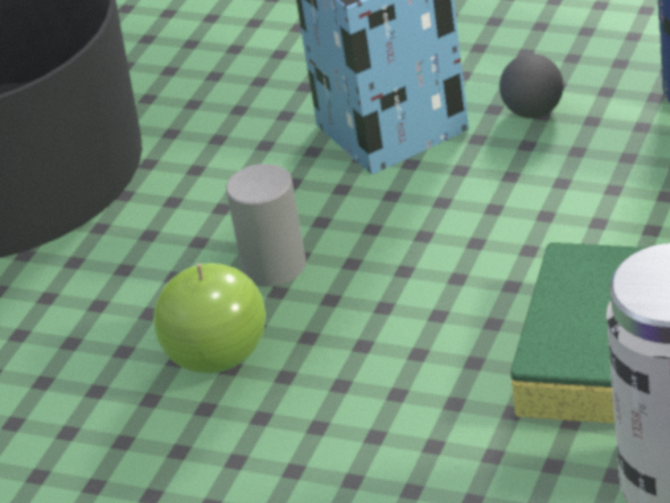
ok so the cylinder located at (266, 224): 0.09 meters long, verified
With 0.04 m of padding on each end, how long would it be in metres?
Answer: 0.17 m
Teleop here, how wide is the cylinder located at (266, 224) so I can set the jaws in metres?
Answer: 0.05 m
